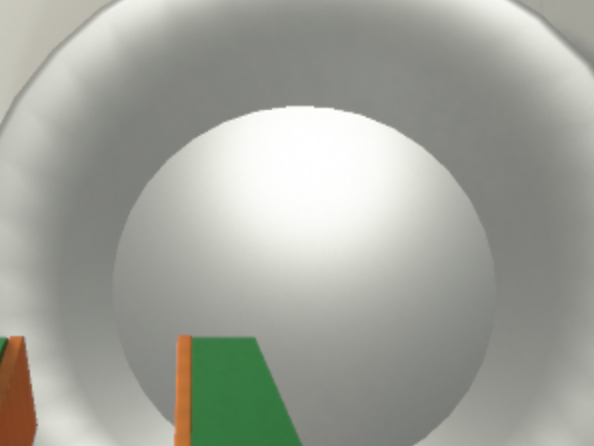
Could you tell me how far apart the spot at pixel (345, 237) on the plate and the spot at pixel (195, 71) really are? roughly 7.7 cm
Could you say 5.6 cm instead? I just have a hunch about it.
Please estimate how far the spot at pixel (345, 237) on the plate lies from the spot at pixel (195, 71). roughly 7.7 cm
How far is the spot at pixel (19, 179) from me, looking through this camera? roughly 25.5 cm
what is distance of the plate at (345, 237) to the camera roughly 27 cm
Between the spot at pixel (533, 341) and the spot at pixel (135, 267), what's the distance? roughly 14.1 cm
